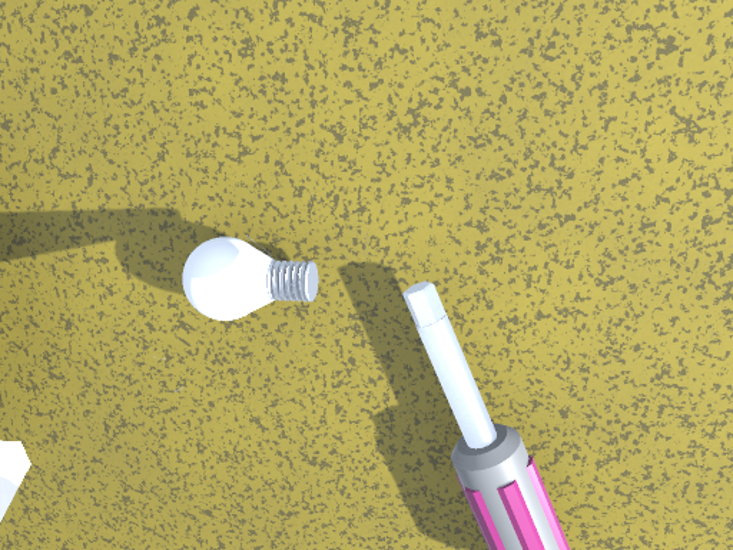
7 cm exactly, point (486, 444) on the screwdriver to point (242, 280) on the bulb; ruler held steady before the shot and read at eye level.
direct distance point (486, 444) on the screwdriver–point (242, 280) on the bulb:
7 cm
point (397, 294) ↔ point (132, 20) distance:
9 cm
